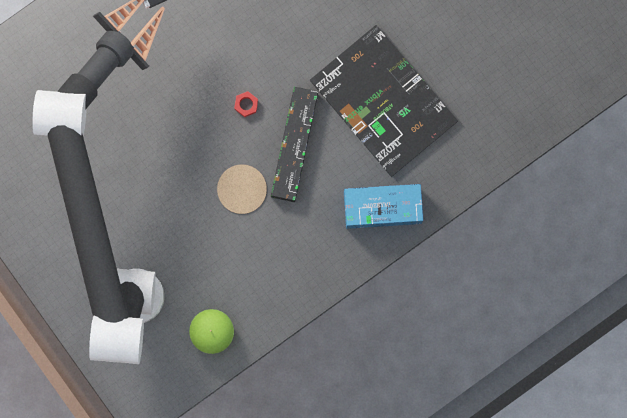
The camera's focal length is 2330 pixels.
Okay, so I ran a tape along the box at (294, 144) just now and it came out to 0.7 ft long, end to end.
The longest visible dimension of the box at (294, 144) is 0.7 ft.
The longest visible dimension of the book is 0.8 ft.
